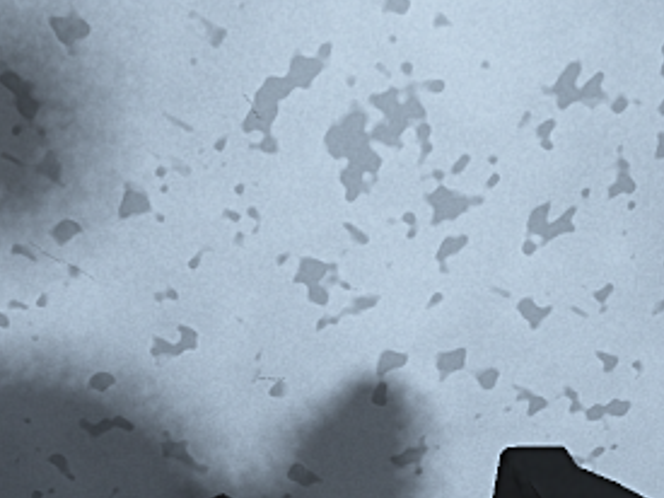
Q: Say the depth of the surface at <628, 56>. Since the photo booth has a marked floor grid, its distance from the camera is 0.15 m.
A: 0.15 m
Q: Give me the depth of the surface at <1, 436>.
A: 0.152 m
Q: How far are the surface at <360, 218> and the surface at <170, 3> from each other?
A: 0.048 m
